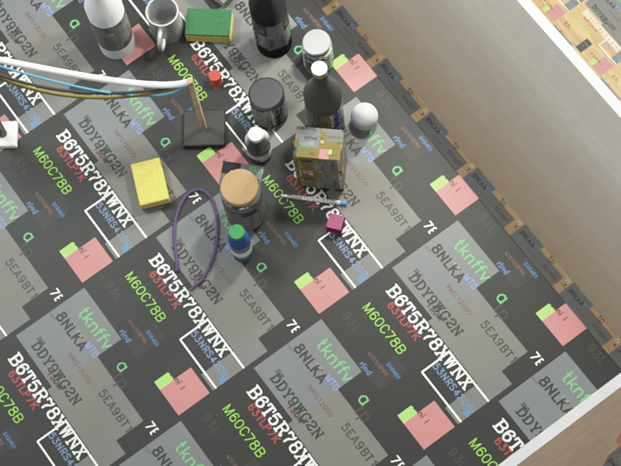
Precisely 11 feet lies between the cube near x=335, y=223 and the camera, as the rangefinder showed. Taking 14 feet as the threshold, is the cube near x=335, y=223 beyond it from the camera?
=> no
